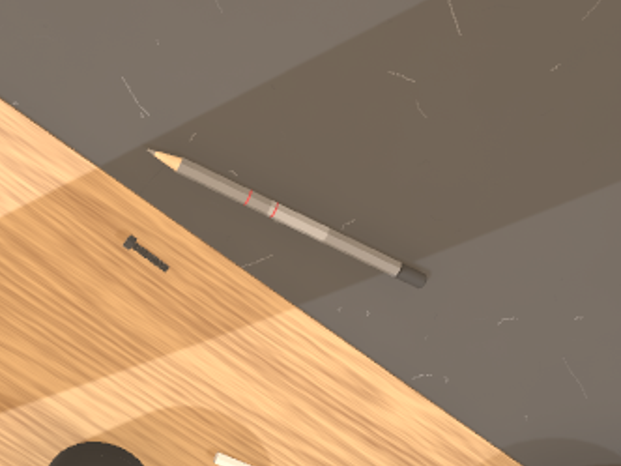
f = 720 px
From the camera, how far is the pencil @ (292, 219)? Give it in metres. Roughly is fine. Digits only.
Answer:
0.33
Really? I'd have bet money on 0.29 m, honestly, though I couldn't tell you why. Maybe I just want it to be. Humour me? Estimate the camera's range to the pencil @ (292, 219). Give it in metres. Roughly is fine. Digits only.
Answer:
0.33
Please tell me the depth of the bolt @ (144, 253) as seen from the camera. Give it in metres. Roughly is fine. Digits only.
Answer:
0.32
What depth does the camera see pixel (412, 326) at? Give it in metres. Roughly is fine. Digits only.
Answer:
0.36
